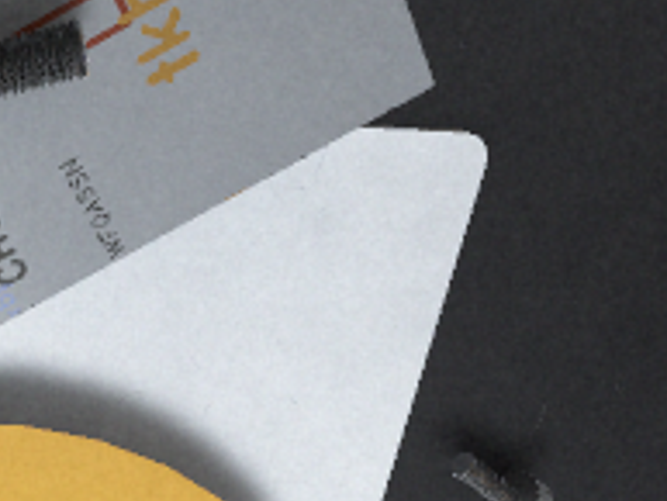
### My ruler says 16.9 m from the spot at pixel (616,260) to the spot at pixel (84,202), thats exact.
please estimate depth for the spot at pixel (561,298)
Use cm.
40.2 centimetres

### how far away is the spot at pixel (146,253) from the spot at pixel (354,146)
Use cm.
5.8 centimetres

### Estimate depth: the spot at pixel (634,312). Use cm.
41.4 centimetres

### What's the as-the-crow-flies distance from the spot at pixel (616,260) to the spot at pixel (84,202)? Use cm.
About 16.9 centimetres, going by the photo. Is 16.9 m a typo?

